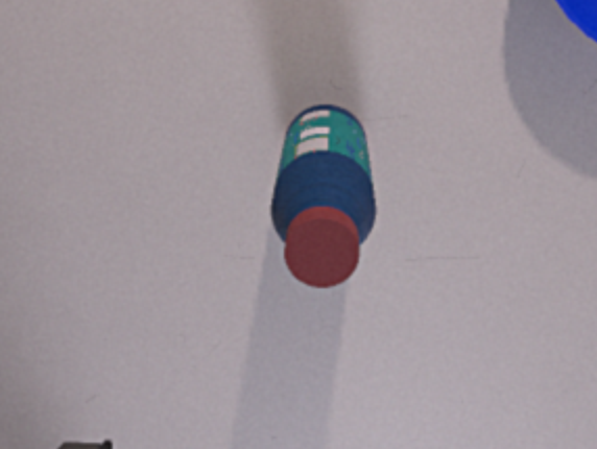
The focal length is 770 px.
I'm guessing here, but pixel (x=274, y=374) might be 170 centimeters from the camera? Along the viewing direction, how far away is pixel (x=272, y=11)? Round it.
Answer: 42 centimeters
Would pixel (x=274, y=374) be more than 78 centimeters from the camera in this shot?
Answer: nope
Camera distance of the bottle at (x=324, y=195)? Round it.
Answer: 32 centimeters
